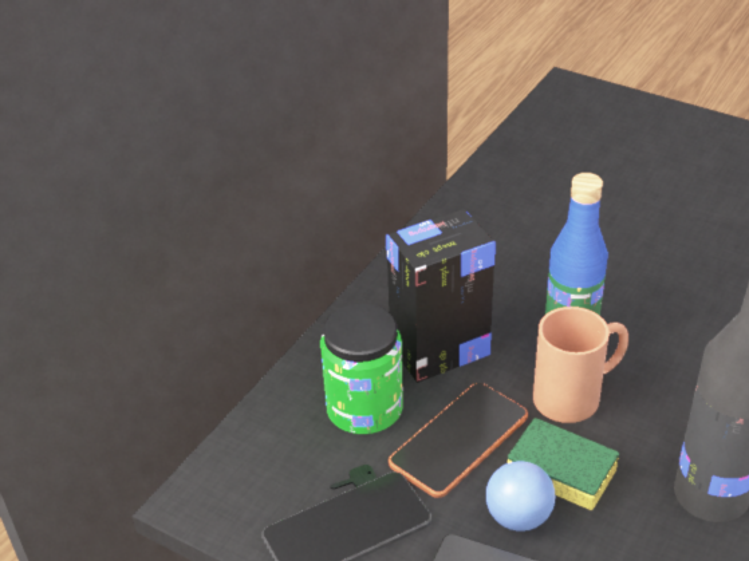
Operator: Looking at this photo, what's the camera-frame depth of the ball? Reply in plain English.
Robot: Roughly 107.1 cm.
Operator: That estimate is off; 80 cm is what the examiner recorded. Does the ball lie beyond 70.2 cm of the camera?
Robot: Yes
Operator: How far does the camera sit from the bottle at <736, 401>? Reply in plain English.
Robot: 75.2 cm.
